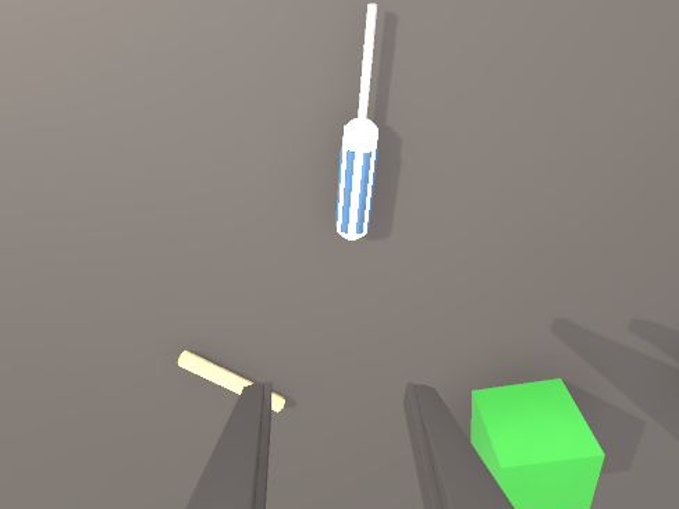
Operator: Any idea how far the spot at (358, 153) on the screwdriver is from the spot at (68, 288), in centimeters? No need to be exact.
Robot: About 15 cm.
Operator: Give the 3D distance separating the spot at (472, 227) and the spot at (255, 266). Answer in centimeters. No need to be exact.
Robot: Just about 10 cm.
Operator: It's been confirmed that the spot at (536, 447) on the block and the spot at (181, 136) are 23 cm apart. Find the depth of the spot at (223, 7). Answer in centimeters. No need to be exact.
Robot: 18 cm.
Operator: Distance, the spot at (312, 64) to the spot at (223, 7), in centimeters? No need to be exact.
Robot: Straight line: 4 cm.
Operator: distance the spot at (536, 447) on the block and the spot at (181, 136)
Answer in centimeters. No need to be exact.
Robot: It's 23 cm, as stated.
